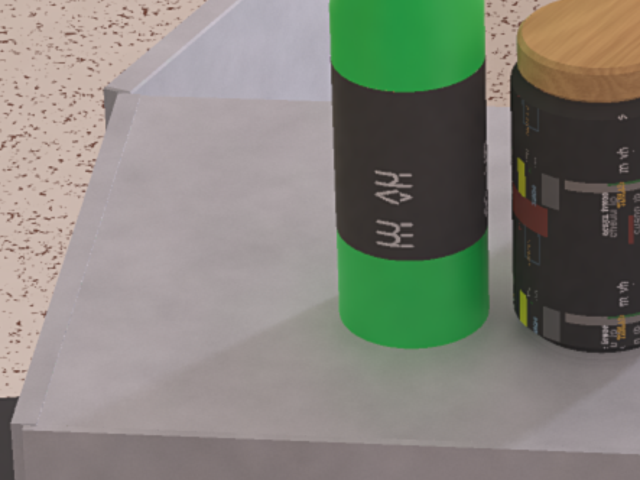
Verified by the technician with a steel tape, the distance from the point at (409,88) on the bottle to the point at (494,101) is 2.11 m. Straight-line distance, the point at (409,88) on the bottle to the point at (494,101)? The stated value is 2.11 m.
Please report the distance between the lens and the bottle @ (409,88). 1.62 m from the camera.
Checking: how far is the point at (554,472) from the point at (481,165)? I get 0.11 m.
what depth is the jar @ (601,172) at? Depth: 1.62 m.
